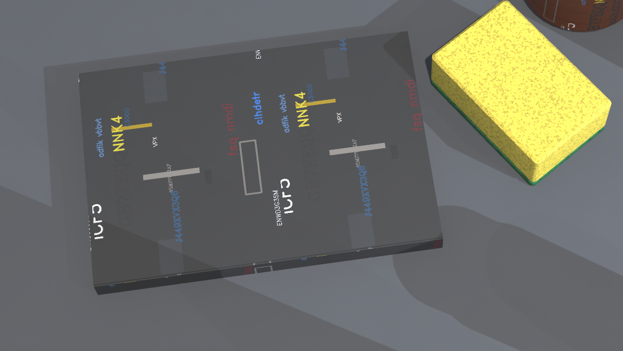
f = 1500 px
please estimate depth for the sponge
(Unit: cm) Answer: 96.9 cm.
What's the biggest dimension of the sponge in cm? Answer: 10.9 cm.
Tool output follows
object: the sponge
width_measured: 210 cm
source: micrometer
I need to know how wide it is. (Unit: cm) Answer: It looks closer to 7.4 cm, so I'd double-check that 210 cm.
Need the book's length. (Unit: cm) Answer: 22.2 cm.
